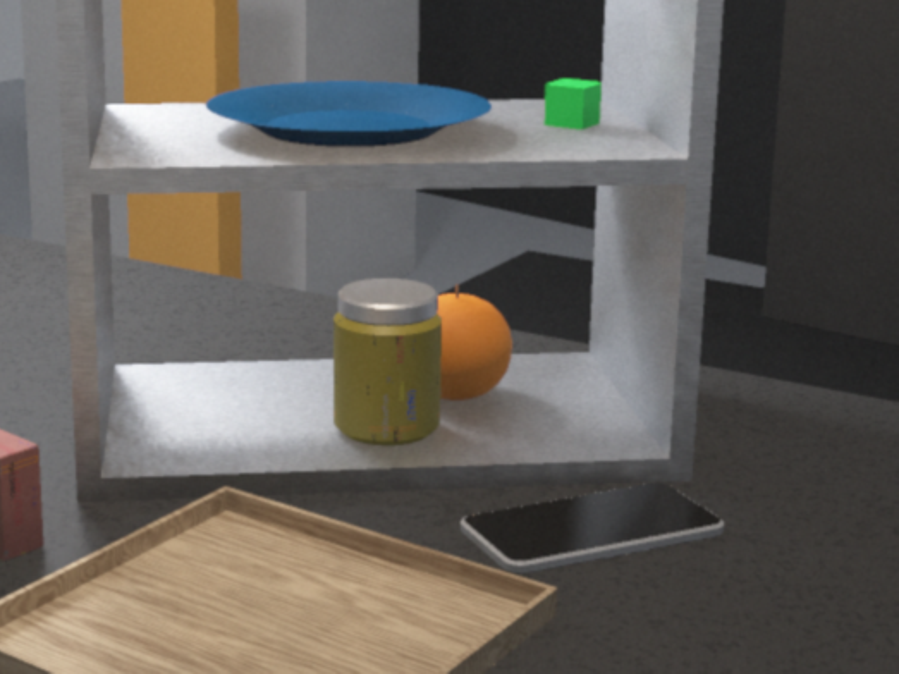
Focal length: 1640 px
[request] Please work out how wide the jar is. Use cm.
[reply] 7
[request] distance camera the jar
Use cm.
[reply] 112
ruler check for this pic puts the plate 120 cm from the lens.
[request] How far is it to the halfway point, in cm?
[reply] 60
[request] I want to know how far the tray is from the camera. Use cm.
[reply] 94
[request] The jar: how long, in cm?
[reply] 12
